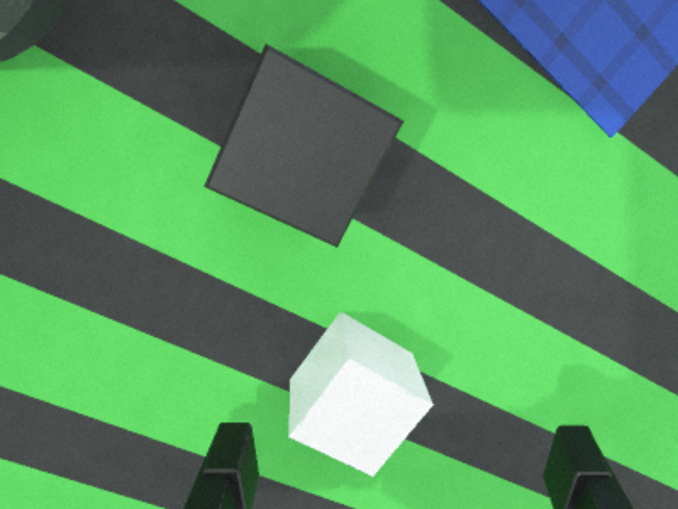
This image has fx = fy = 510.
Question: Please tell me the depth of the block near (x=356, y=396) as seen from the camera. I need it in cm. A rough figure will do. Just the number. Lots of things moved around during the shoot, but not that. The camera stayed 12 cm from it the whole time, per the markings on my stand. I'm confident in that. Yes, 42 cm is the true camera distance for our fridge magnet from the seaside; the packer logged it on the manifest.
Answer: 12

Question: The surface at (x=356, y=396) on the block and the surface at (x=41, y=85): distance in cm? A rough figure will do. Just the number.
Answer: 10

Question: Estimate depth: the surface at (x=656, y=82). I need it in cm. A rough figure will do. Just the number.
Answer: 12

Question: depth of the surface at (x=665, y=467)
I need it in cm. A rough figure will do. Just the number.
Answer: 17

